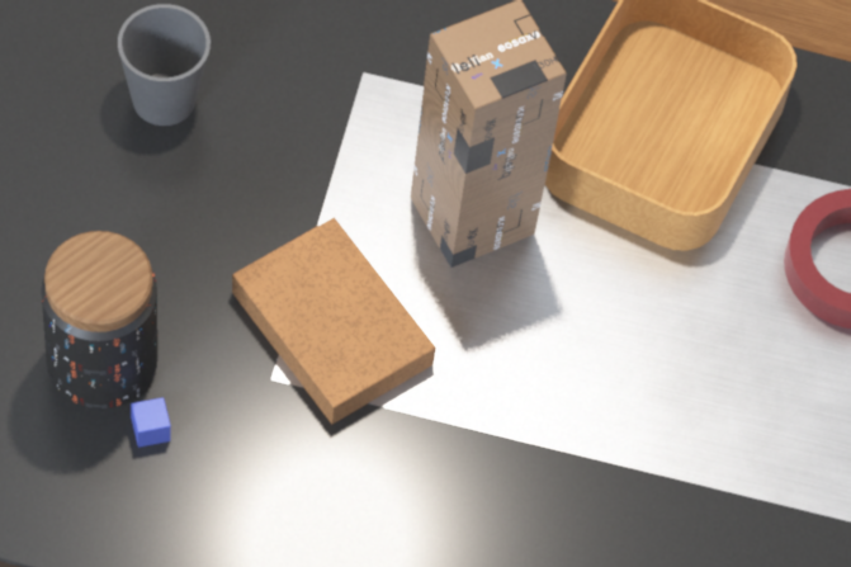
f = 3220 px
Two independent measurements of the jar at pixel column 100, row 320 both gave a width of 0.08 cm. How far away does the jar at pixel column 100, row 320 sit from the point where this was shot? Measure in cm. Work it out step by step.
0.08 cm can't be right, so I'll go by the picture.
Physical size: about 7.9 cm
Endpoints: (43, 319), (156, 319)
Size in the image = 156 - 43 = 113 px
Distance from the camera = focal length * physical size / size in the image = 3220 * 7.9 / 113 = 225.1 cm
